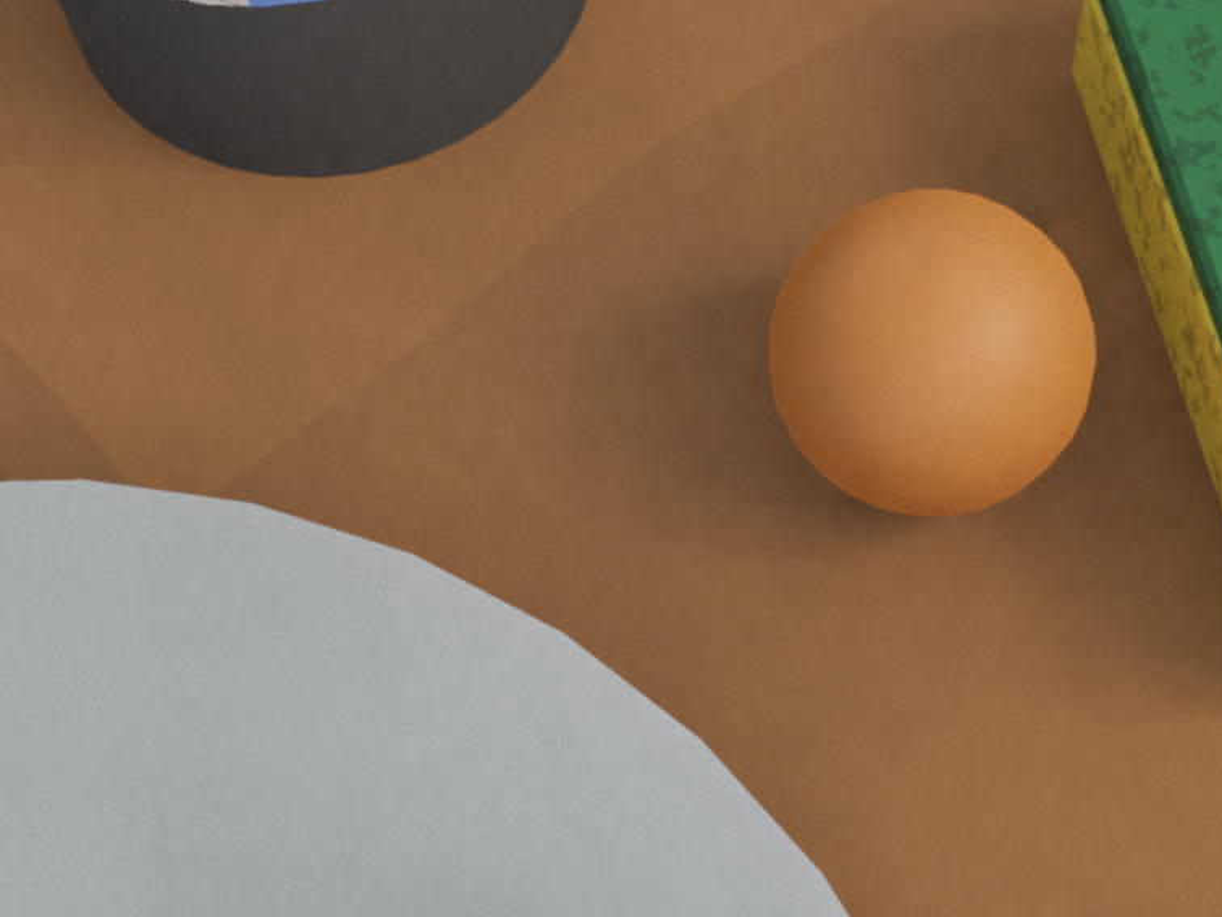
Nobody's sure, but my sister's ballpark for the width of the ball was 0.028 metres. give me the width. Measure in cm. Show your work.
Distance from the camera: about 29.7 cm
Opposite edges: (770, 352), (1095, 352)
Apparent size = 1095 - 770 = 325 px
Focal length: about 2500 px
Physical size = distance from the camera * apparent size / focal length = 29.7 * 325 / 2500 = 3.9 cm
